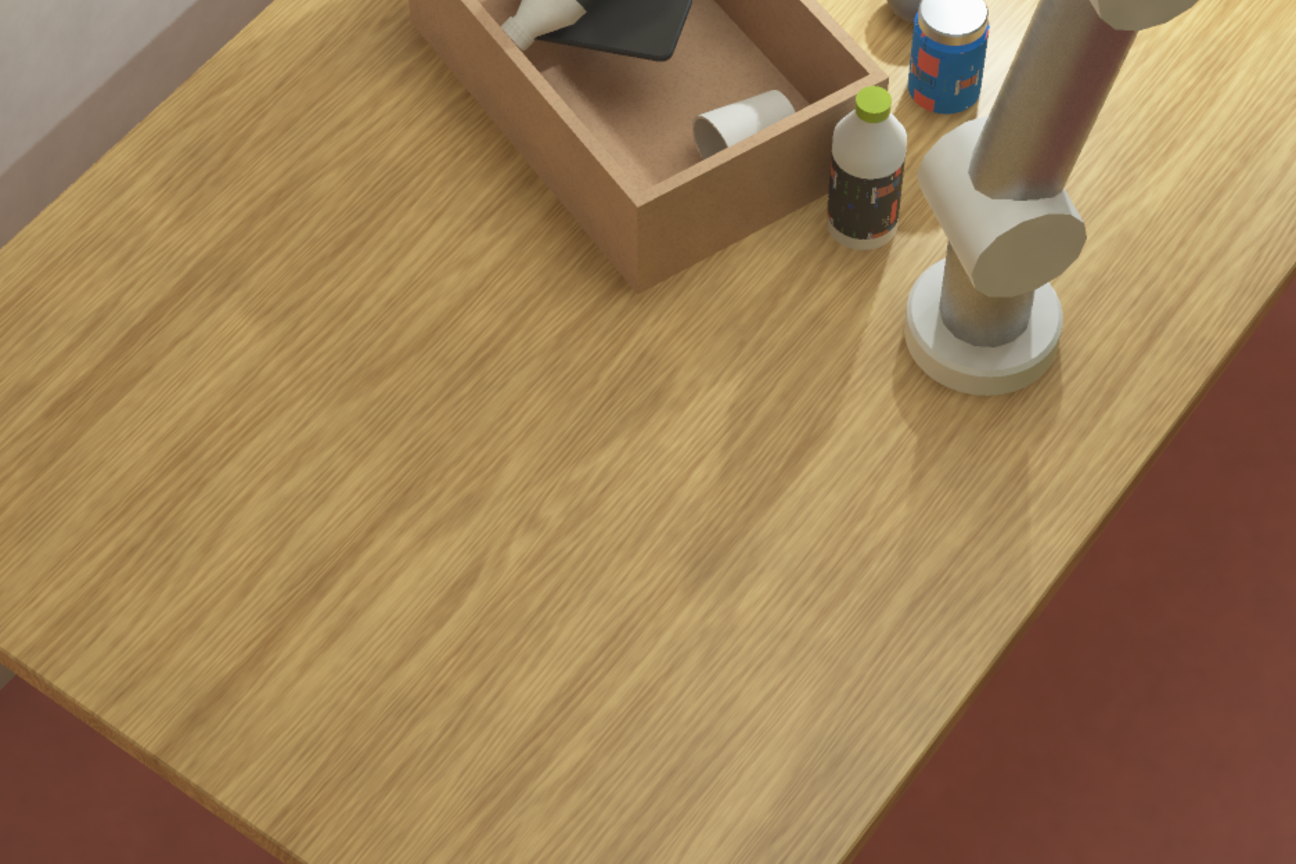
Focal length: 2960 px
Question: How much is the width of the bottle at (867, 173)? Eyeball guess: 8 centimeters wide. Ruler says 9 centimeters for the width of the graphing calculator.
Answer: 6 centimeters

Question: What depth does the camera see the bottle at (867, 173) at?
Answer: 251 centimeters

